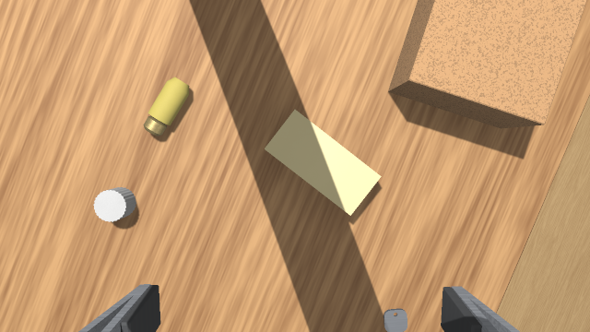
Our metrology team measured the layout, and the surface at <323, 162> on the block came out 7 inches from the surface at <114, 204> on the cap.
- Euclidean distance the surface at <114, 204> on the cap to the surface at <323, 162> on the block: 7 inches
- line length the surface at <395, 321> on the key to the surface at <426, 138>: 7 inches
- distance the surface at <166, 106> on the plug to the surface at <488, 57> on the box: 10 inches
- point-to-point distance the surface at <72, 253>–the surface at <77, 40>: 7 inches
